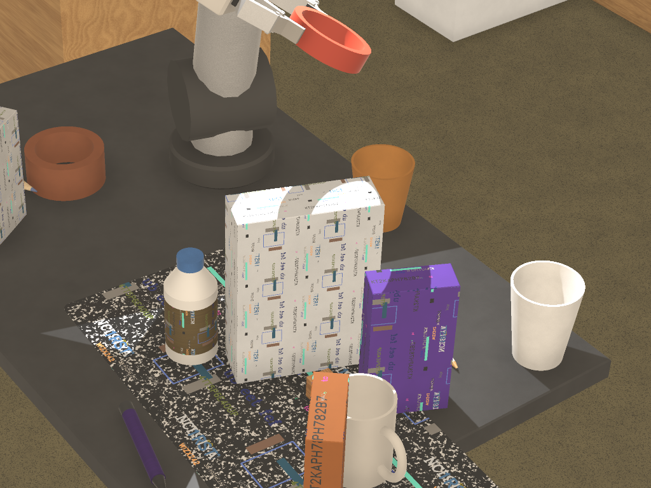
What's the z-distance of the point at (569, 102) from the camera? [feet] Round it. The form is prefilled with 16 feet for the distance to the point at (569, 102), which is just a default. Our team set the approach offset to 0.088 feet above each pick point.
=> 12 feet
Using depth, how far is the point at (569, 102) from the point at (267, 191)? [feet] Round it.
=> 6 feet
